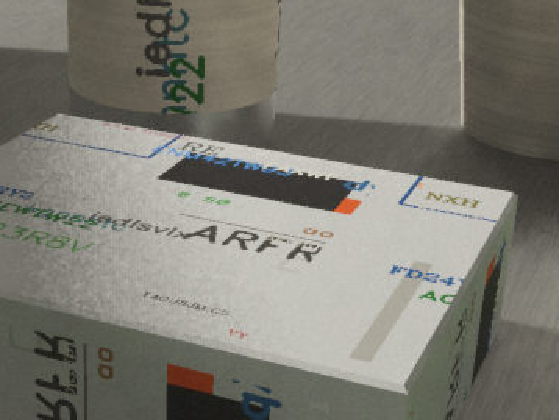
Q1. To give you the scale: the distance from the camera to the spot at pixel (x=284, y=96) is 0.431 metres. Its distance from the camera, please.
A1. 0.431 metres.

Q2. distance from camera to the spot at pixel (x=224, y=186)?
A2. It's 0.258 metres away.

